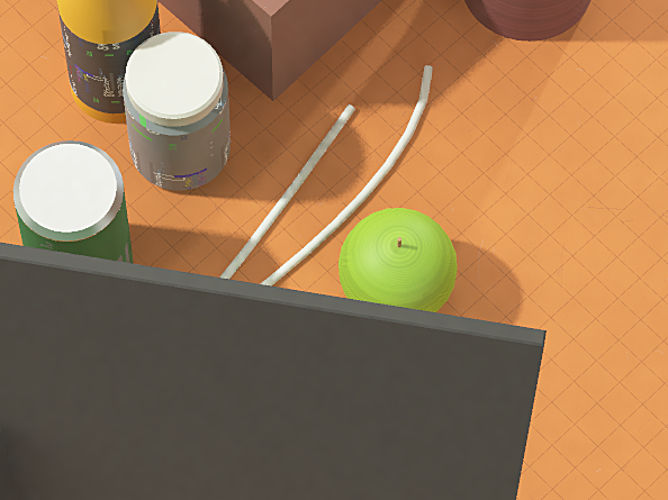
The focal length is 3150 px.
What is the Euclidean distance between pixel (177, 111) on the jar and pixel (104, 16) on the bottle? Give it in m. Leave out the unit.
0.07
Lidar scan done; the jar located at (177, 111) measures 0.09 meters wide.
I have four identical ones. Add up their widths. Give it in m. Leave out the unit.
0.36
